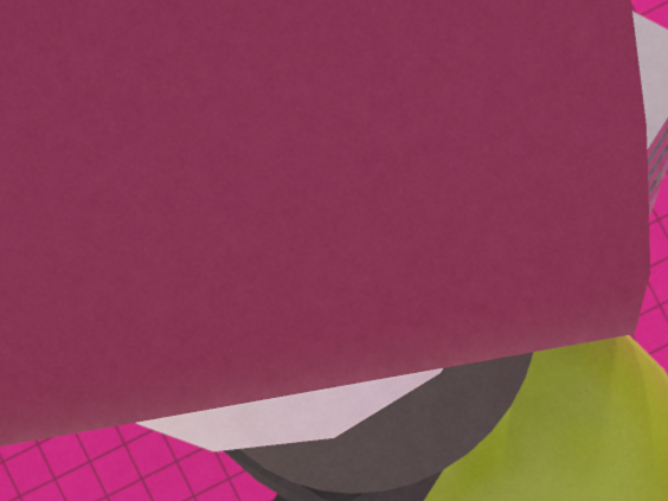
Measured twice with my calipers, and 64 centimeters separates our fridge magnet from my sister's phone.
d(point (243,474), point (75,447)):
4.8 centimeters.
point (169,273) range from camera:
30.2 centimeters.
